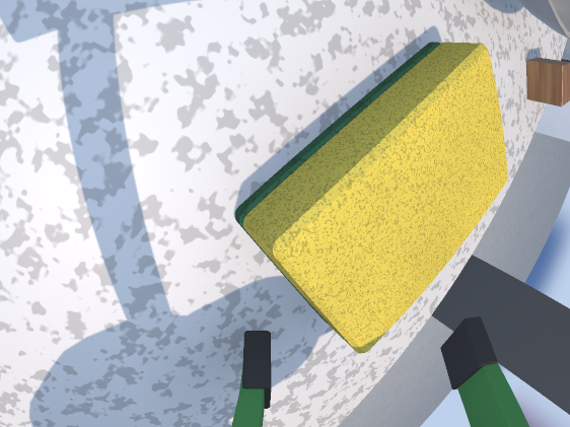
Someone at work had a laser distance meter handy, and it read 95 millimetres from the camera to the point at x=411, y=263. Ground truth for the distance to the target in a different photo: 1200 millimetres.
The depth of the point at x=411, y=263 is 95 millimetres.
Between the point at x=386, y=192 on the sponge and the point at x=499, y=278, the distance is 1087 millimetres.
